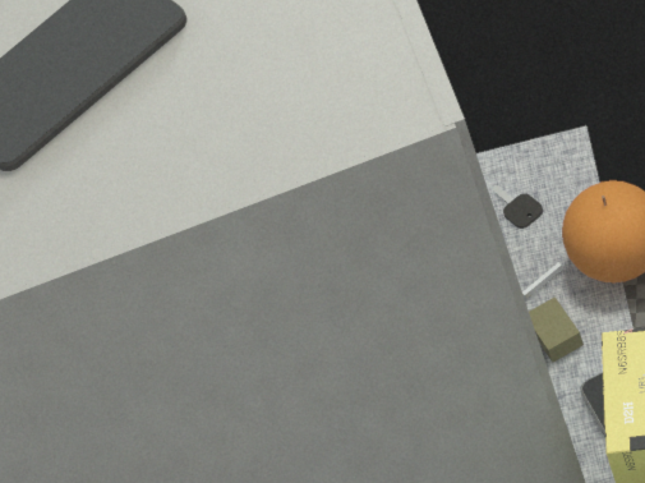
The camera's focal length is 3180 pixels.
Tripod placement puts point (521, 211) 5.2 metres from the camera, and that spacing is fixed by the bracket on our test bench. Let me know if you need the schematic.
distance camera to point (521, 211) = 5.2 metres.
